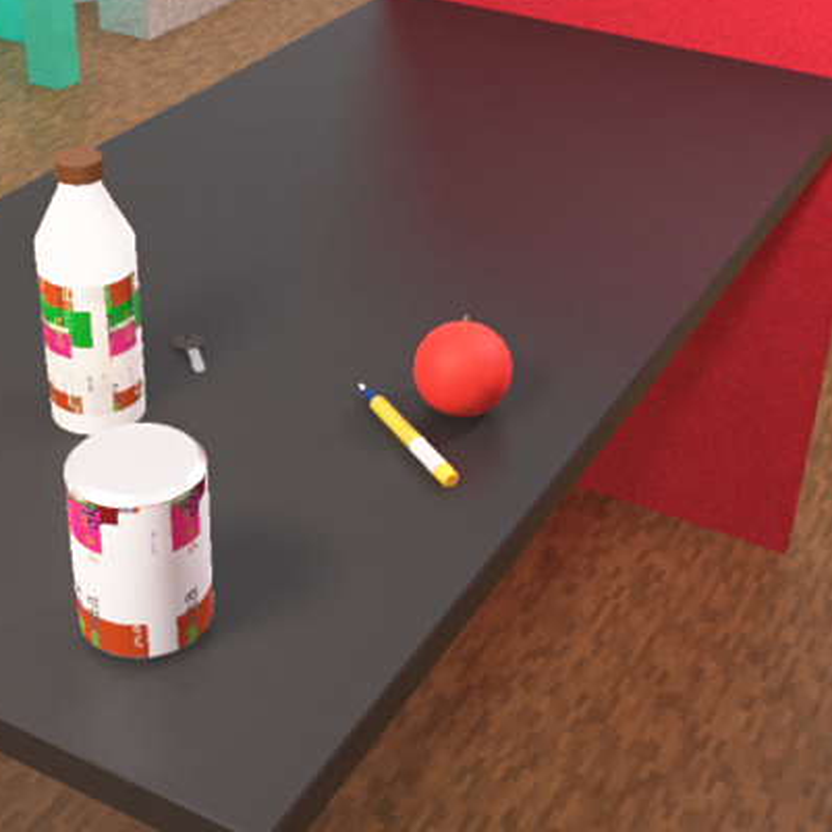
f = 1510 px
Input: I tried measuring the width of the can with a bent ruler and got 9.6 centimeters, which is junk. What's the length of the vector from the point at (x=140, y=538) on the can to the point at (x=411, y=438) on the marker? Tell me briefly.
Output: About 26.2 centimeters apart.
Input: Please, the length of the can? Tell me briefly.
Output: Roughly 12.6 centimeters.
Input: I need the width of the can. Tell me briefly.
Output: Something like 7.1 centimeters.
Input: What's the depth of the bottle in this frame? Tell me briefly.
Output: 95.6 centimeters or so.
